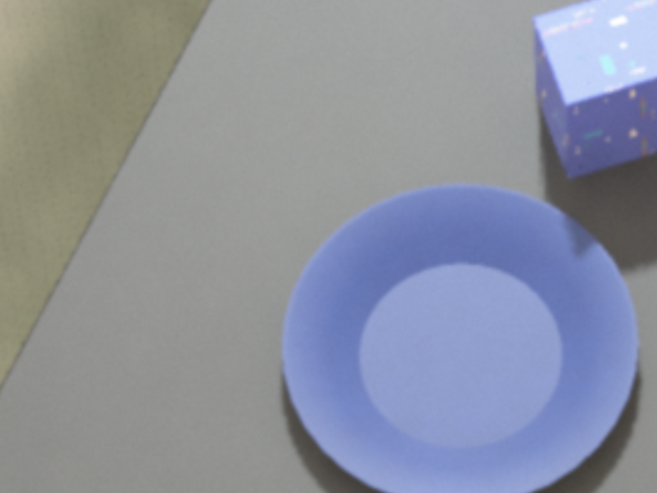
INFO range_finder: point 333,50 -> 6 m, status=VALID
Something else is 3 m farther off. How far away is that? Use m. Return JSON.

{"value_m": 9}

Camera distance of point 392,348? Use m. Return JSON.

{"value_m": 5.9}

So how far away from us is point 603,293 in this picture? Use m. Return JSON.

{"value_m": 5.9}

